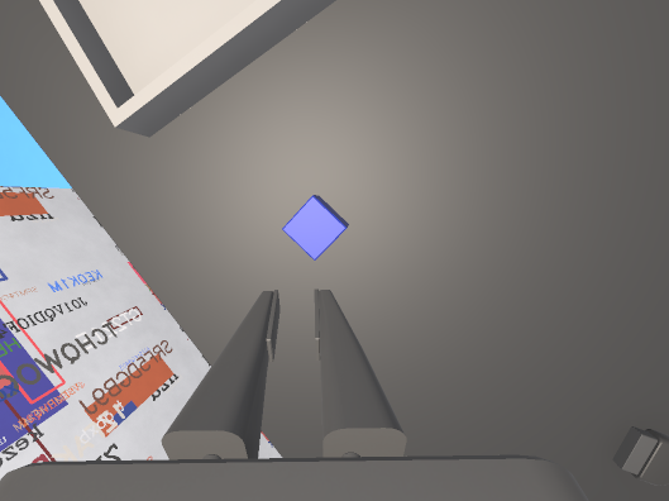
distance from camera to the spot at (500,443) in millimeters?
222 mm
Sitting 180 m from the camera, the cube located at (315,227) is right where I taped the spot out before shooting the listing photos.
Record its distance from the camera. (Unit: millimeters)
I think there's been a mix-up: it looks like 182 mm, not 180 m.
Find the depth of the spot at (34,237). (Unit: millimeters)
512 mm
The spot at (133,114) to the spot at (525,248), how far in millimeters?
244 mm
